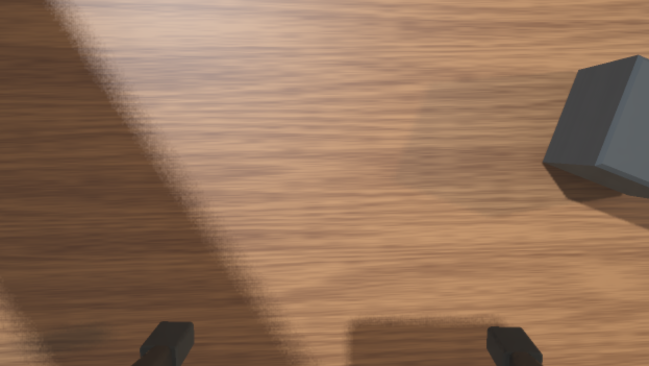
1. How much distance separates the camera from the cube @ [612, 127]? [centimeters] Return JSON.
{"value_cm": 18.8}
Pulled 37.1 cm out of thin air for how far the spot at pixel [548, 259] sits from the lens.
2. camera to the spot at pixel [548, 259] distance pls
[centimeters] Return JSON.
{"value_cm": 23.3}
